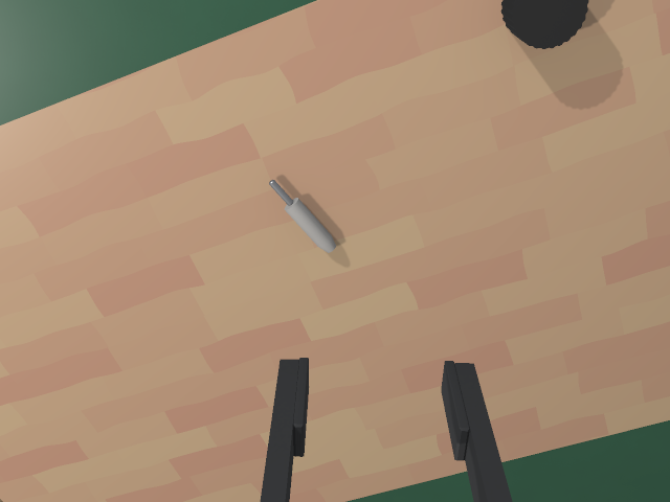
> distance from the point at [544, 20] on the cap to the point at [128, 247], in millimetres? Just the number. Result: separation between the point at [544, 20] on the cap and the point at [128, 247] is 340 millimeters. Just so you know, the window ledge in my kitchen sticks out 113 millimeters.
340
